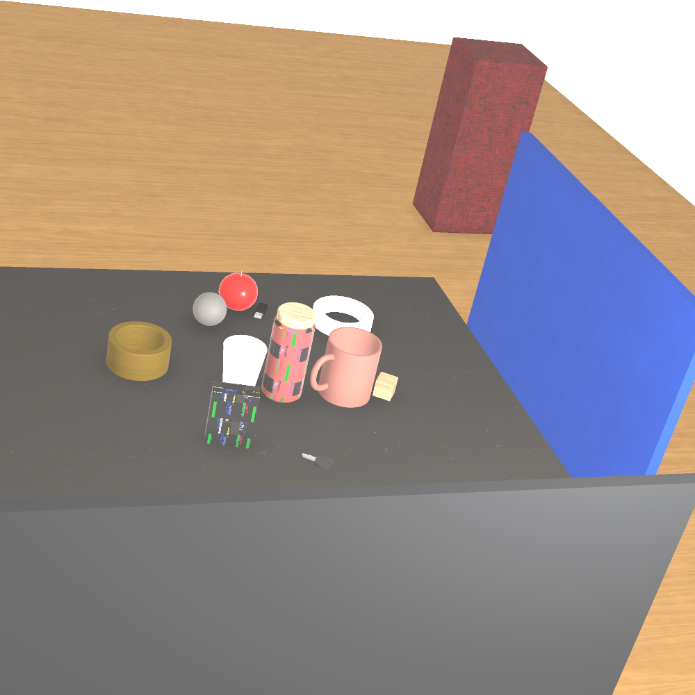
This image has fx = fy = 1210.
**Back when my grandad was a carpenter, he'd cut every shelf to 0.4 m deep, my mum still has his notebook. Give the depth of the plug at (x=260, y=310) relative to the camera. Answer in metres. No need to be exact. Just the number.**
2.1

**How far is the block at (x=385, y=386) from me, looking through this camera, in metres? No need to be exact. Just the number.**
1.9

